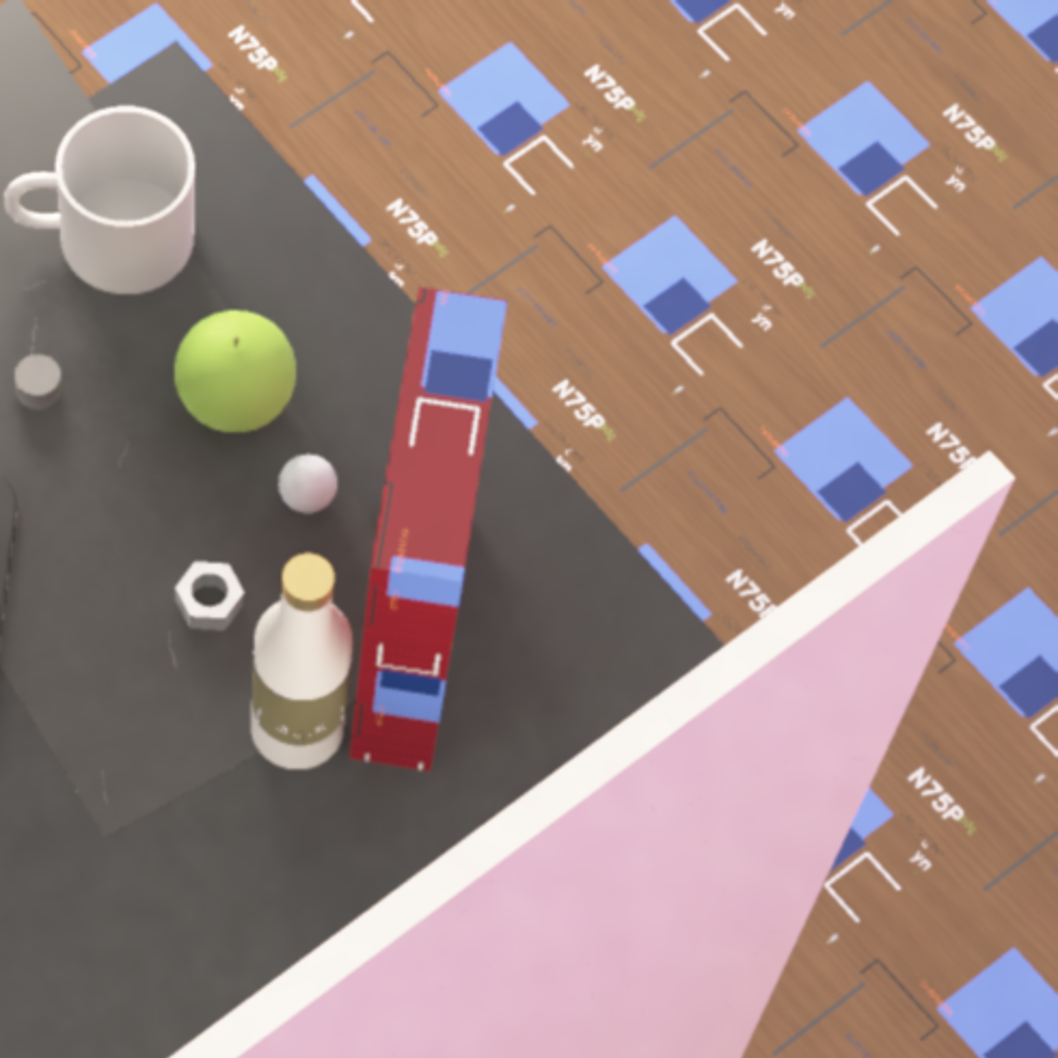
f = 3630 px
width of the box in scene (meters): 0.05
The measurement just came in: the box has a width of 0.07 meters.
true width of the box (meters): 0.07
